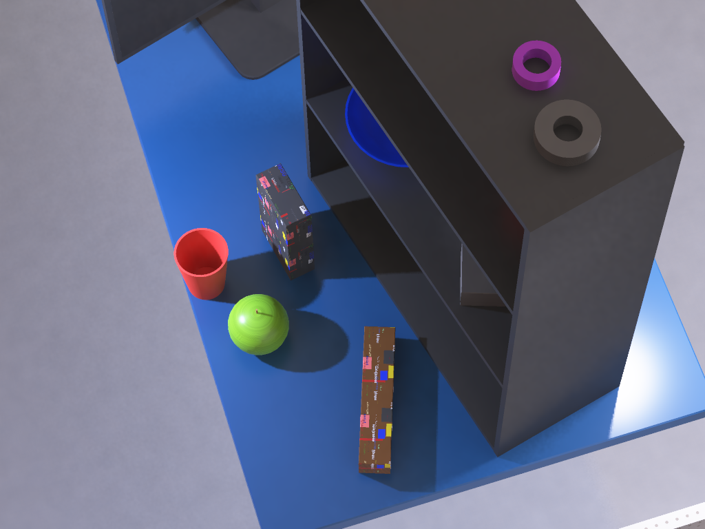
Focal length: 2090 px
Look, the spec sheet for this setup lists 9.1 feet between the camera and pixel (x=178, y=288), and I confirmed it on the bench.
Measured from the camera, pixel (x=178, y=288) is 9.1 feet away.
